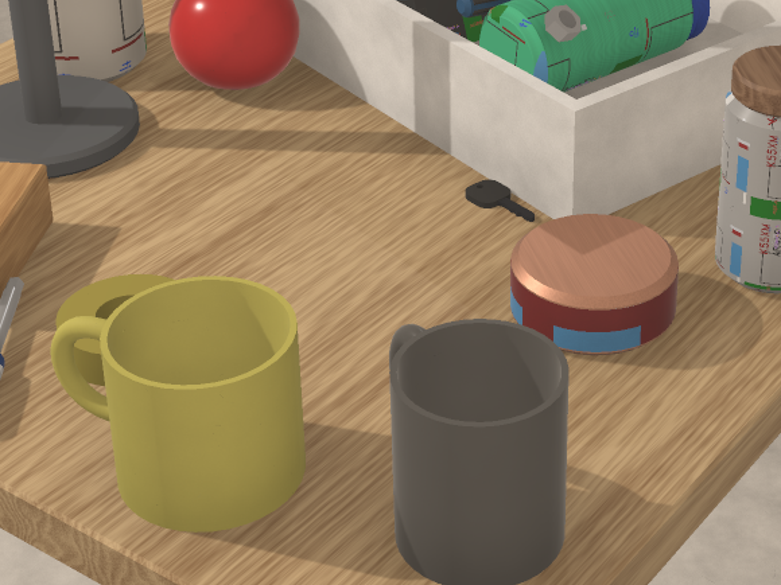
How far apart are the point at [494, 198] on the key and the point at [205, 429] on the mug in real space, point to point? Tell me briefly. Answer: The distance is about 30.2 cm.
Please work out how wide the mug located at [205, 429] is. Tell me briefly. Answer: 8.7 cm wide.
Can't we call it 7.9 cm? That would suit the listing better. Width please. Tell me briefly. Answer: 8.7 cm or so.
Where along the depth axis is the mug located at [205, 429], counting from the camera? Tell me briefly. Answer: Around 75 cm.
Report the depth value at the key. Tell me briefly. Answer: Approximately 101.6 cm.
